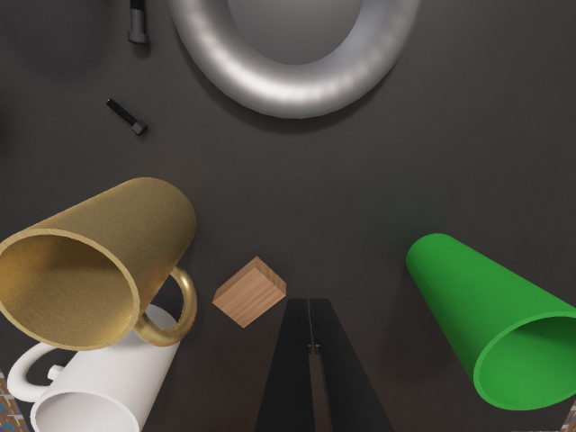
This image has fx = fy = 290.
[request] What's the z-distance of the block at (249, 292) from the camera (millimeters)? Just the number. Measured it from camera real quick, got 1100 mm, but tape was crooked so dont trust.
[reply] 238
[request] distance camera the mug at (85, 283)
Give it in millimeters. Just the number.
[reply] 189
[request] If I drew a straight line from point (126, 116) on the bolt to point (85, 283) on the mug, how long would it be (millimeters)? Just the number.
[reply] 115
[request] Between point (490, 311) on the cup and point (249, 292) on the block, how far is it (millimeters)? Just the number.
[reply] 164
